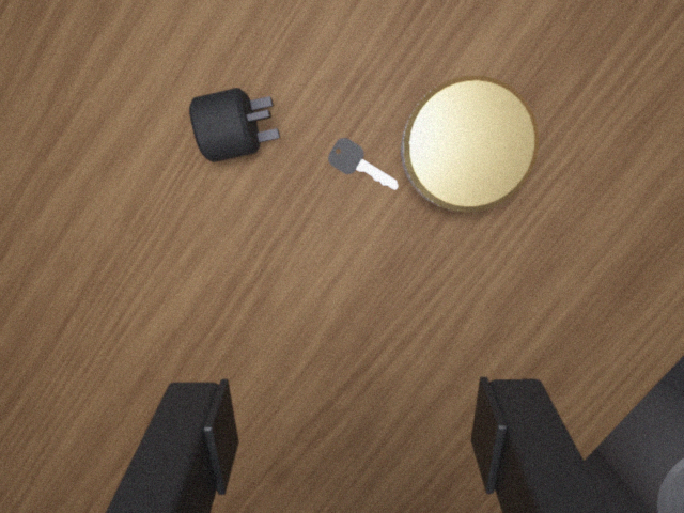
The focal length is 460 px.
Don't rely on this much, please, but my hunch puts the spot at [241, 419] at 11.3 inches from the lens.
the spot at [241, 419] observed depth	14.6 inches
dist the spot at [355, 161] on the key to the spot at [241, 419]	8.7 inches
